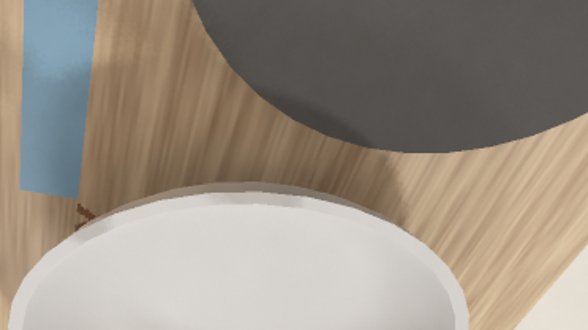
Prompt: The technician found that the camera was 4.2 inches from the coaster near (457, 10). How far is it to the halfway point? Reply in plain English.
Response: That would be 2.1 inches.

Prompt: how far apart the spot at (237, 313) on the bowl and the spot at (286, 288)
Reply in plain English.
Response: A string stretched from the spot at (237, 313) on the bowl to the spot at (286, 288) would measure 0.6 inches.

